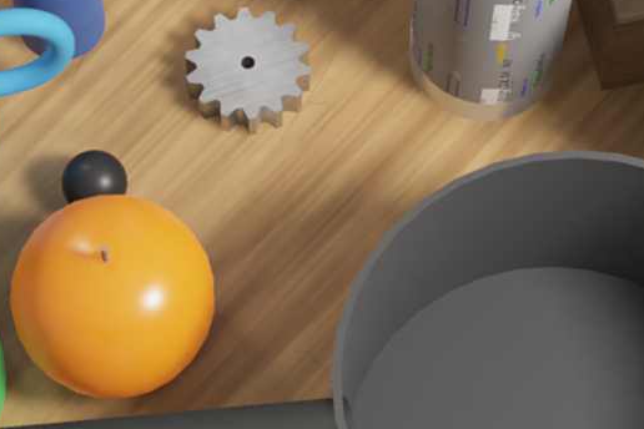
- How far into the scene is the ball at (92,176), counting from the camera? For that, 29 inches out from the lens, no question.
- Depth: 29 inches.
